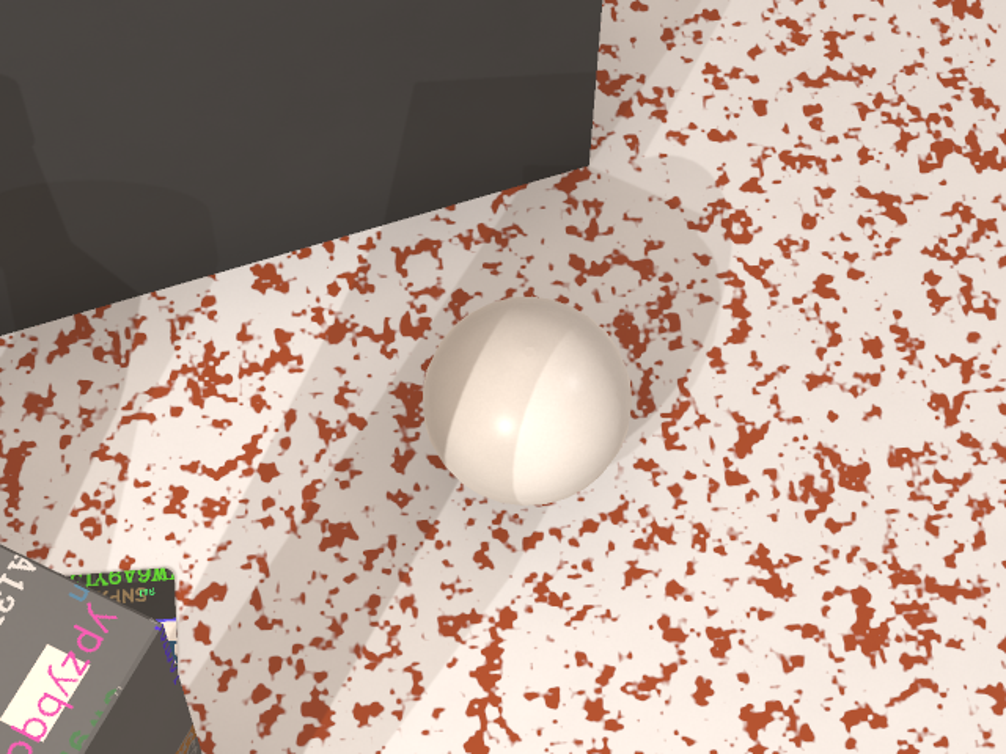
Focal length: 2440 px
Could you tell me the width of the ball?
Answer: 0.055 m
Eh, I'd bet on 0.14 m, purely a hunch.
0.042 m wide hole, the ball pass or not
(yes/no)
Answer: No
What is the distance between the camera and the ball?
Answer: 0.635 m
